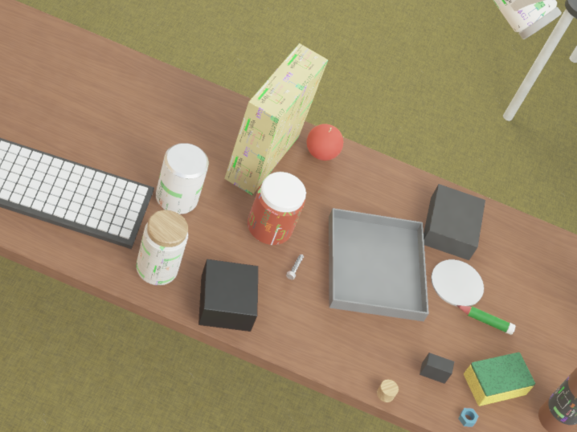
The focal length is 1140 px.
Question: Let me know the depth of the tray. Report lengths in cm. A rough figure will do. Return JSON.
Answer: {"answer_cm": 198}

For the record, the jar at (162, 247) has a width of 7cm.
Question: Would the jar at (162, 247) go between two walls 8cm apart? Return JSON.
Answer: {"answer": true}

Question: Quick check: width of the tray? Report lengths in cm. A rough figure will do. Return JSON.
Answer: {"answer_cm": 18}

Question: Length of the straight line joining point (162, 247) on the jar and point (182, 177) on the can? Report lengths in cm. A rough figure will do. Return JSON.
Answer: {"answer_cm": 15}

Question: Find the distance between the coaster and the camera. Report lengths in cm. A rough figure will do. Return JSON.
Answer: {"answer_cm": 209}

